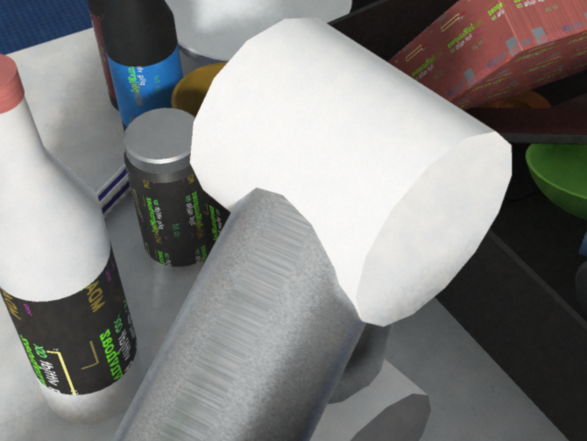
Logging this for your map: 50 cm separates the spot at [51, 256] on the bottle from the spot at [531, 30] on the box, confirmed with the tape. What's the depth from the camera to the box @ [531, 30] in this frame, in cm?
about 96.2 cm
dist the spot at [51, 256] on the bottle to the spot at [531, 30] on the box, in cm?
50 cm
